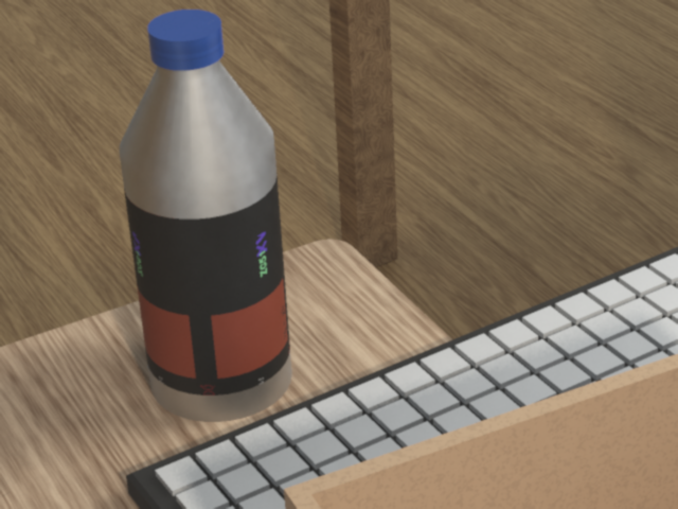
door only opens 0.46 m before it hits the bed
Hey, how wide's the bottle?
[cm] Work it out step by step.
Depth ~ 72.8 cm
Edge pixels: (128, 221), (279, 209)
Size in the image = sqrt((279 - 128)**2 + (221 - 209)**2) = 151 px
Focal length ~ 1710 px
Actual size = depth * size in the image / focal length = 72.8 * 151 / 1710 = 6.4 cm
